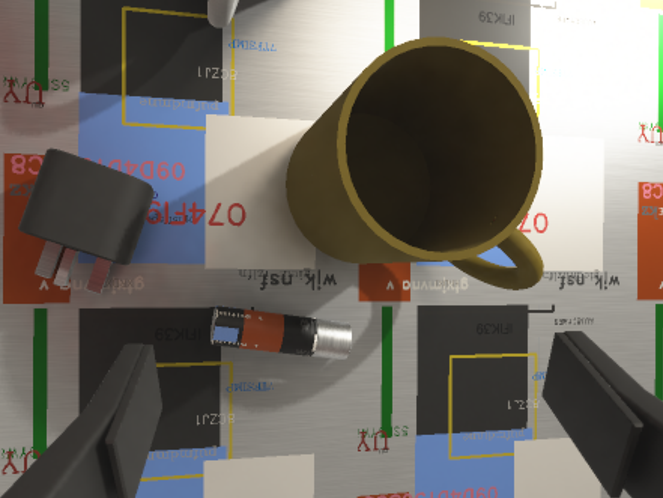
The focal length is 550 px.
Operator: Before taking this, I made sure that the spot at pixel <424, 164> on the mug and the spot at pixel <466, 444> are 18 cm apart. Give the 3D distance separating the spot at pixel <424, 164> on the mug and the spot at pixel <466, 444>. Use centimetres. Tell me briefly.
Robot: I'll go with the given 18 cm.
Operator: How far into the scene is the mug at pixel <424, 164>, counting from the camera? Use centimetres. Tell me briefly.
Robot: The depth is 34.9 cm.
